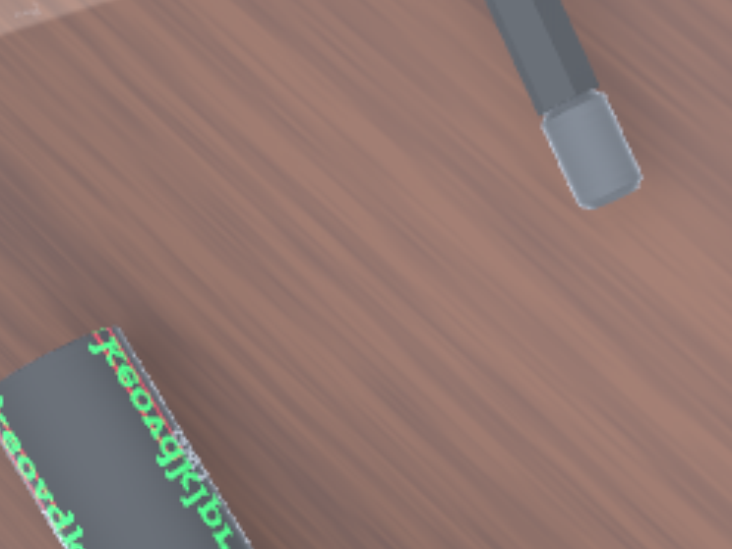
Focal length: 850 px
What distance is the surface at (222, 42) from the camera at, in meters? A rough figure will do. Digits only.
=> 0.11
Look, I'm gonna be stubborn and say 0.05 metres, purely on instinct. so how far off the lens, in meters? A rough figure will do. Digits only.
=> 0.11
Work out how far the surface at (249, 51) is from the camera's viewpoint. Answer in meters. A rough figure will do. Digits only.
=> 0.11
